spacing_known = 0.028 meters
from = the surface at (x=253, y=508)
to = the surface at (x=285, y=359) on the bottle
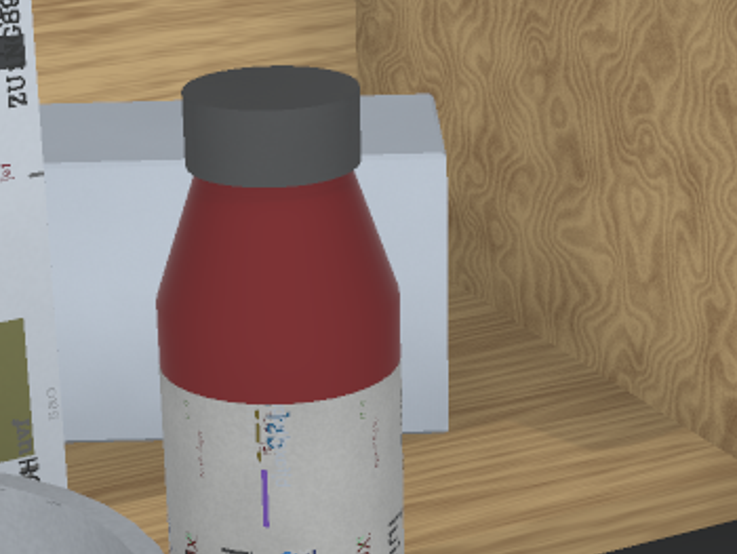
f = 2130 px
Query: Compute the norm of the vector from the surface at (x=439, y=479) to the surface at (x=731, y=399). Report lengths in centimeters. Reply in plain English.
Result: Straight line: 6.7 cm.
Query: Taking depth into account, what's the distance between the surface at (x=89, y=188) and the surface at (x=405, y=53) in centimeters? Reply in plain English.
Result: 14.8 cm
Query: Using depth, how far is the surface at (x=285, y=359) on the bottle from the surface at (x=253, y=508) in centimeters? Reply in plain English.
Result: I get 2.8 cm.
